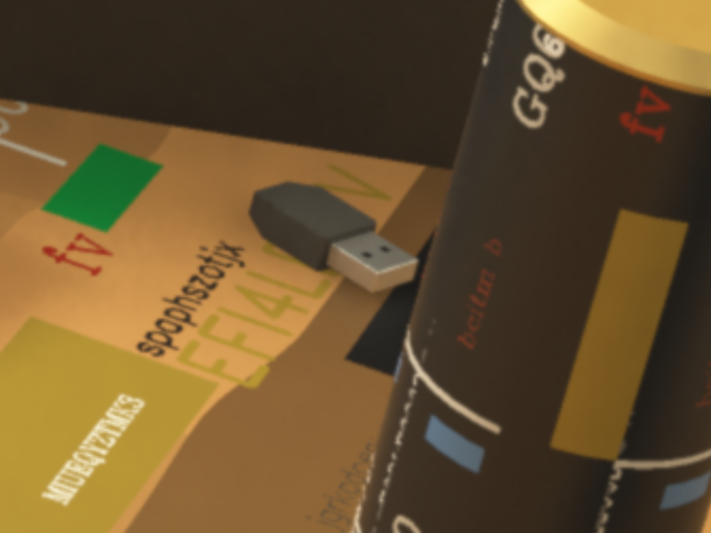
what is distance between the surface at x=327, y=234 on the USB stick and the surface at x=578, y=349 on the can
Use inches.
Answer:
7.6in
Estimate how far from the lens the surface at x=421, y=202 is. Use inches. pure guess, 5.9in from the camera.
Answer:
39.1in
